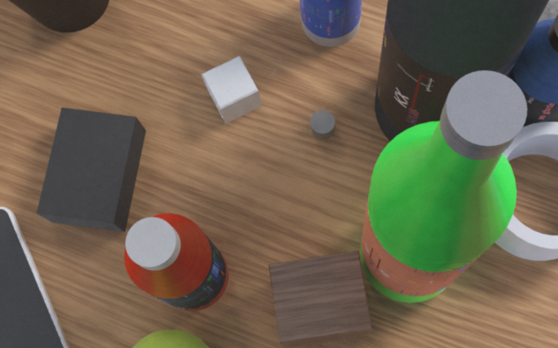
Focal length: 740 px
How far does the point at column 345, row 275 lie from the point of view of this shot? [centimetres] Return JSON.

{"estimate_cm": 49.3}

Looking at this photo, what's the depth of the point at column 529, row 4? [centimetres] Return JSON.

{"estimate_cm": 35.9}

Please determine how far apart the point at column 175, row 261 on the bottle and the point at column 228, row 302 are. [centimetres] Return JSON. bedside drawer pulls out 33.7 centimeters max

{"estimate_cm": 11.7}

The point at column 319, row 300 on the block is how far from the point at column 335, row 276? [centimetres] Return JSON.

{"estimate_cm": 1.9}

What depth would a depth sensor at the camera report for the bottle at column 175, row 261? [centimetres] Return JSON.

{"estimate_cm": 45.3}

